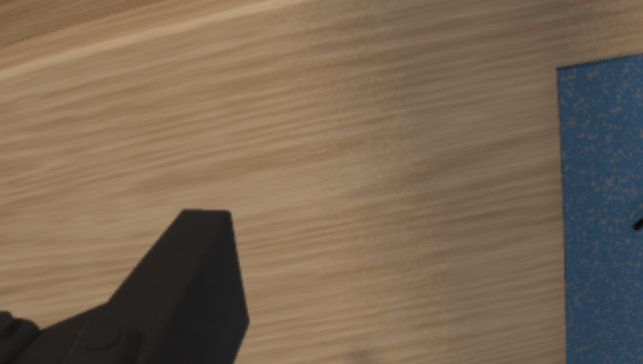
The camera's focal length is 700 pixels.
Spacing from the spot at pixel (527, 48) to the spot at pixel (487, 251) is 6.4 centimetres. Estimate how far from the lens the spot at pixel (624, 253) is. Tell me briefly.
The depth is 19.6 centimetres.

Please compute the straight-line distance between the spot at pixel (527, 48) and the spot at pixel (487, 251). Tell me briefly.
6.4 centimetres

